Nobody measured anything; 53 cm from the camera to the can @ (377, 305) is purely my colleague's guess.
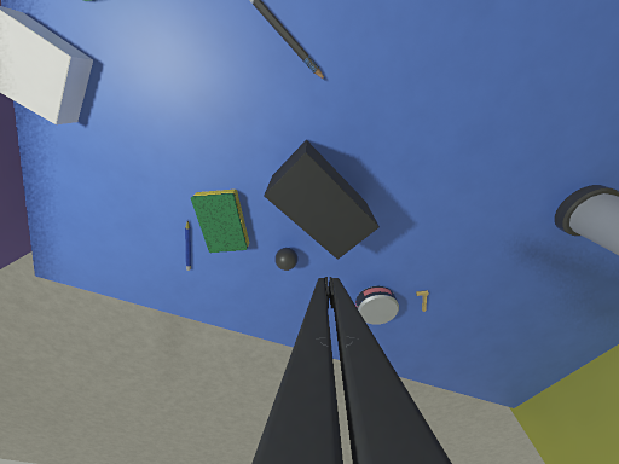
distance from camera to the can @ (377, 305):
49.8 cm
